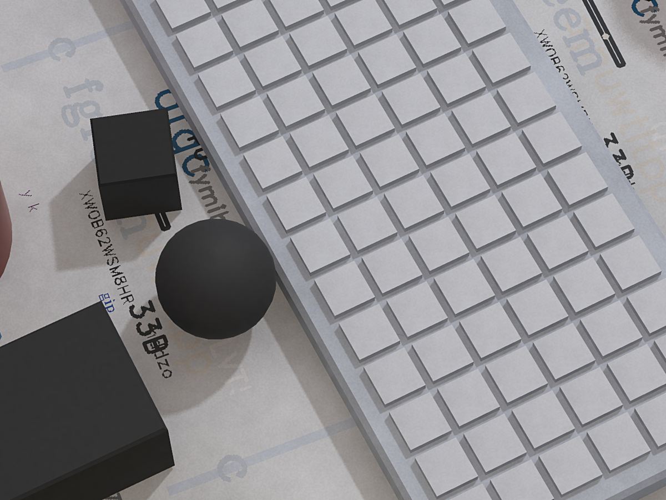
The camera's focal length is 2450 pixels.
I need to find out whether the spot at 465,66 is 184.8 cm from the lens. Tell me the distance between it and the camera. 90.9 cm
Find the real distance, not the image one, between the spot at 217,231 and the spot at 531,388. 12.2 cm
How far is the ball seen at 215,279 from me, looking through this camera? 84.5 cm
